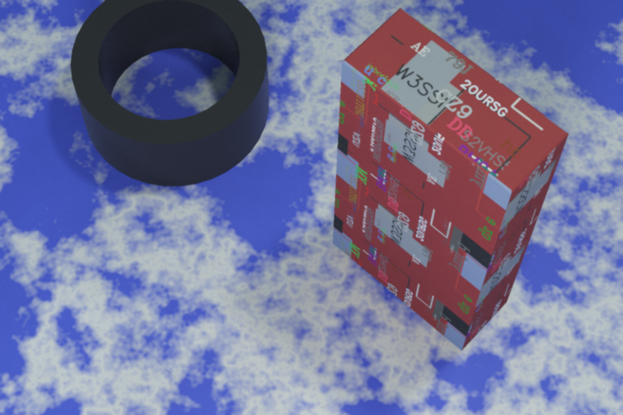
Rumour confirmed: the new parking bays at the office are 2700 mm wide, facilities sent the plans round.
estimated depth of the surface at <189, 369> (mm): 684
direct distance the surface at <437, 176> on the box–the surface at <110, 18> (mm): 245
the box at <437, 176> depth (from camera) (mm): 564
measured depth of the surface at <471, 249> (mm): 591
